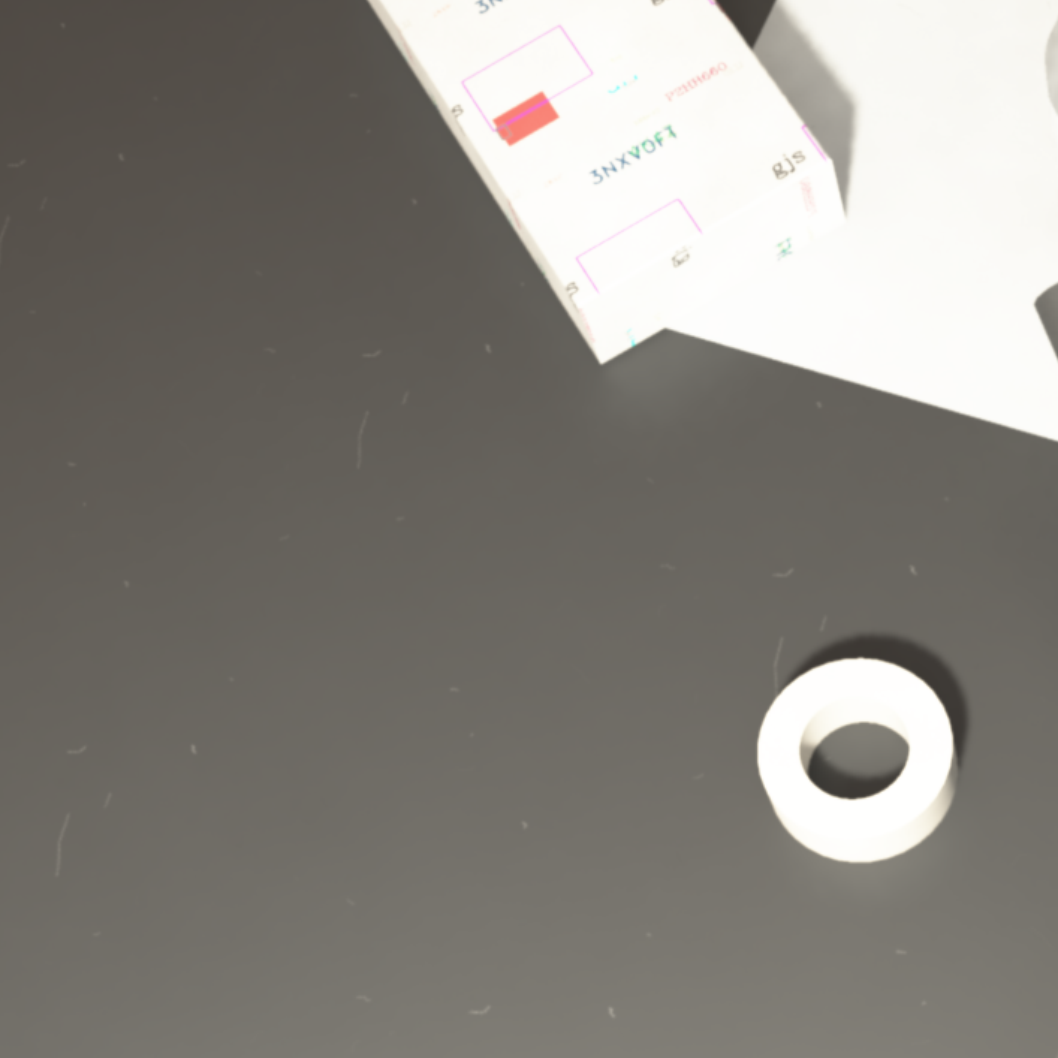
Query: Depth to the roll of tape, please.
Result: 82.8 cm
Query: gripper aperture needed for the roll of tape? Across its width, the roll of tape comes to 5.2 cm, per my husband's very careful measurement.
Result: 5.2 cm
